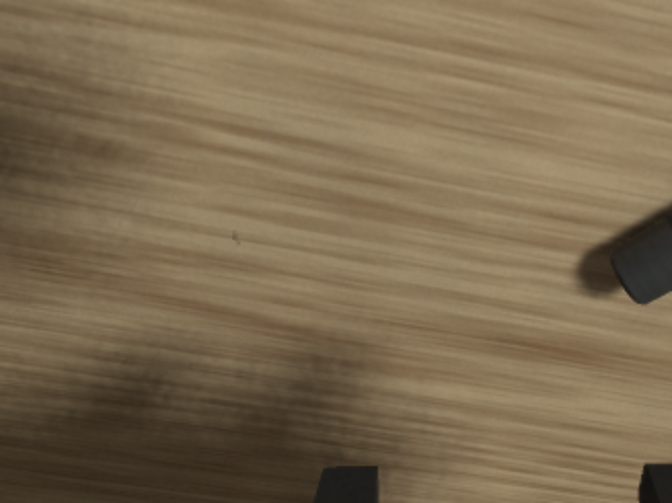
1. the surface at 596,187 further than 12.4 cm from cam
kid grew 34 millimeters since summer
Yes
